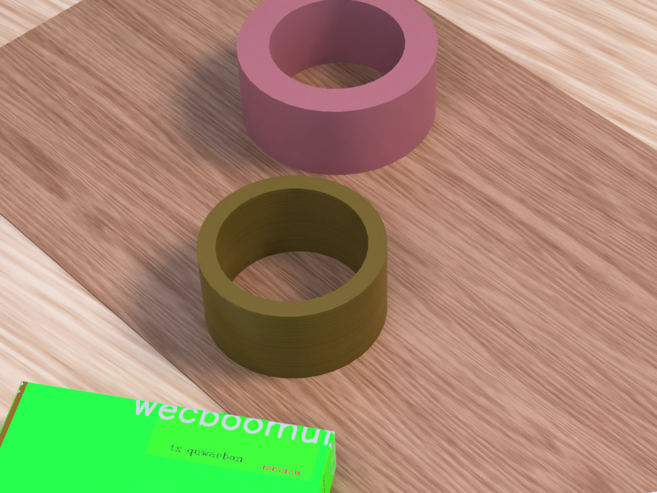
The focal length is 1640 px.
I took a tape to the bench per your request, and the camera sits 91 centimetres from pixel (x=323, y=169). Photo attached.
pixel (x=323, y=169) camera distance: 91 centimetres
